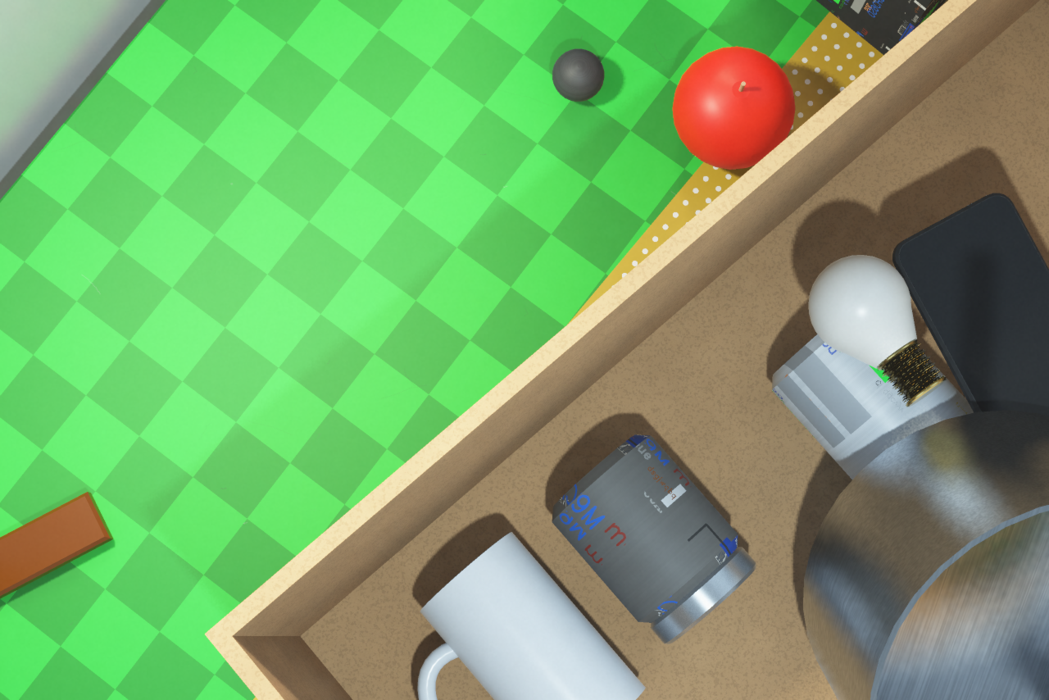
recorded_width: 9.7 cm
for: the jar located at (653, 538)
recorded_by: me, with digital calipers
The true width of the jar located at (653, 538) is 9.7 cm.
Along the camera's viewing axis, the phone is 85.8 cm out.
